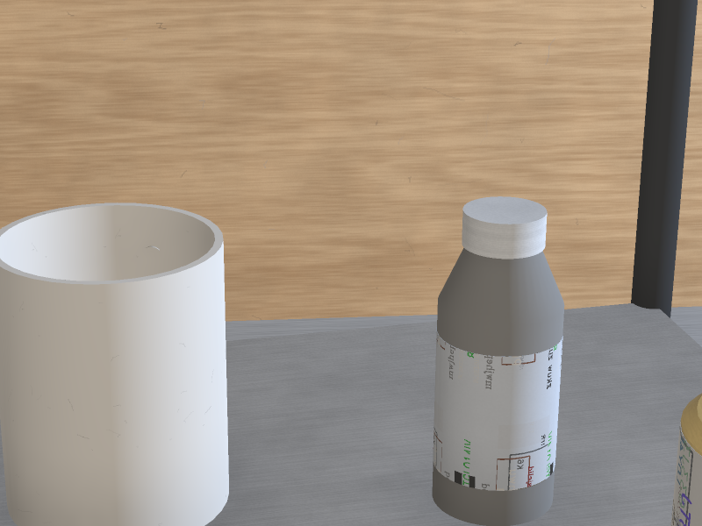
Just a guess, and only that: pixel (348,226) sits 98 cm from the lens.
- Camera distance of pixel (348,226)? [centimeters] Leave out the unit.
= 112.5
